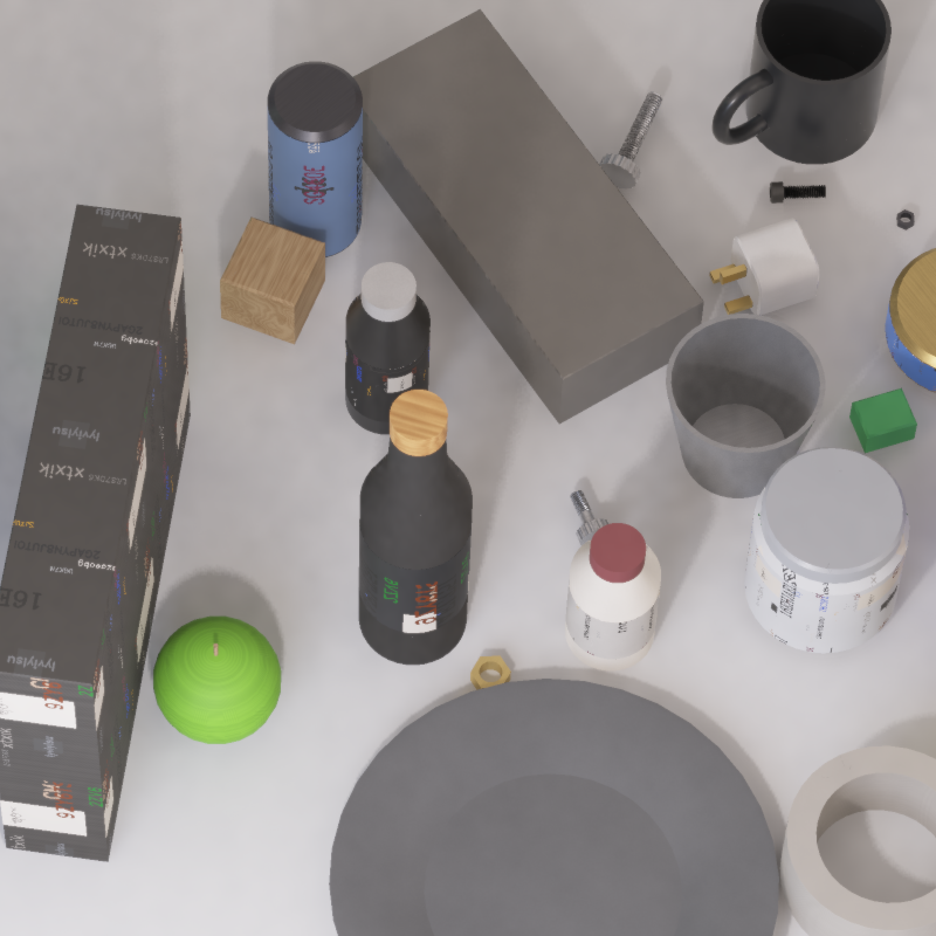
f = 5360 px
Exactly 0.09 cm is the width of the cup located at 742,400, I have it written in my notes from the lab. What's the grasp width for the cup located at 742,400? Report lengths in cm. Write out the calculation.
0.09 cm can't be right, so I'll go by the picture.
Distance ~ 294.1 cm
Opposite edges: (674, 421), (823, 385)
Apparent size = sqrt((823 - 674)**2 + (421 - 385)**2) = 153 px
True size = distance * apparent size / focal length = 294.1 * 153 / 5360 = 8.4 cm
